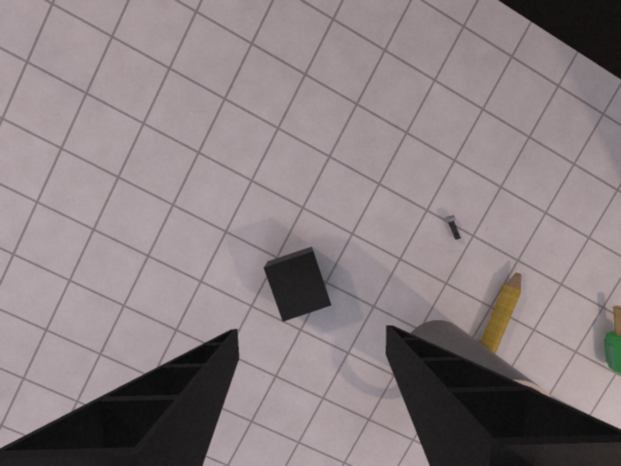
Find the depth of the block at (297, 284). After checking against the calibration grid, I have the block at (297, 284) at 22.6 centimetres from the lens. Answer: 22.6 centimetres
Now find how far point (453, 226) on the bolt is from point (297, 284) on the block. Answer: 16.3 centimetres
